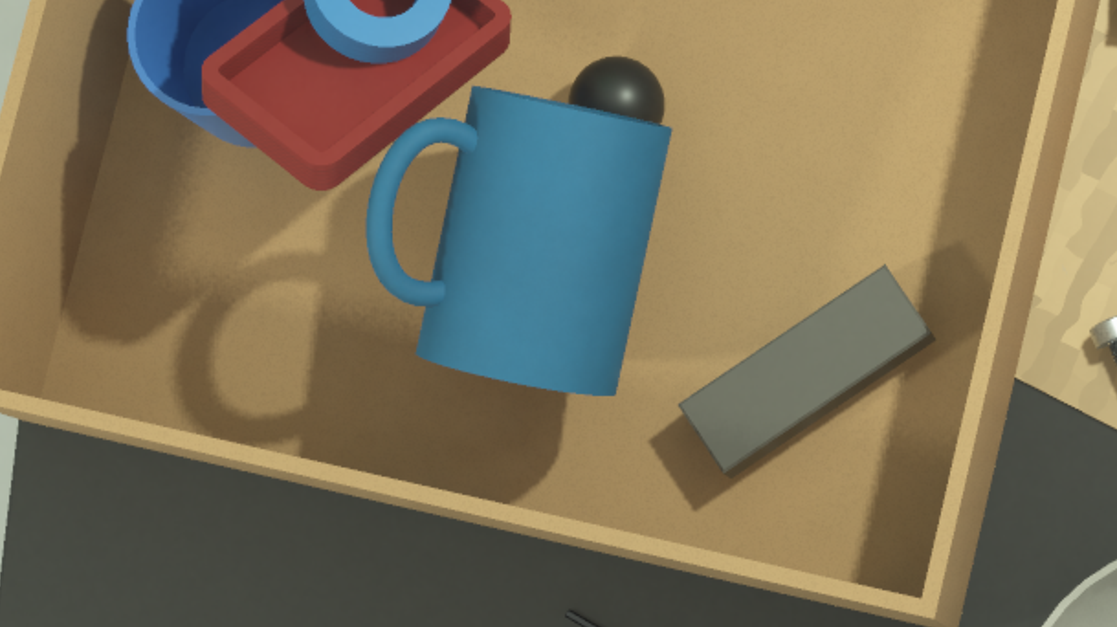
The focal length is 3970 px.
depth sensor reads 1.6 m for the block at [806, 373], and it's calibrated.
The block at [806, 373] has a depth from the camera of 1.6 m.
